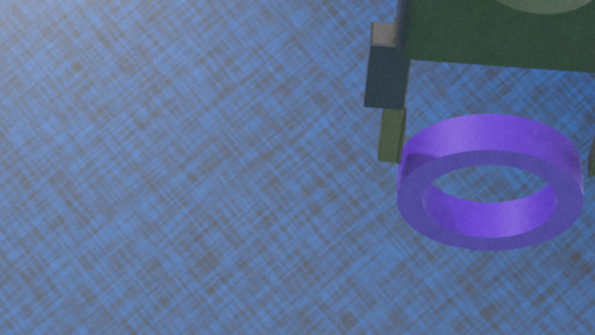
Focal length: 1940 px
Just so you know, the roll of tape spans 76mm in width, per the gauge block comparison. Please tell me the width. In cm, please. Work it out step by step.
True size: about 7.6 cm (from the question)
So the width is 7.6 cm.
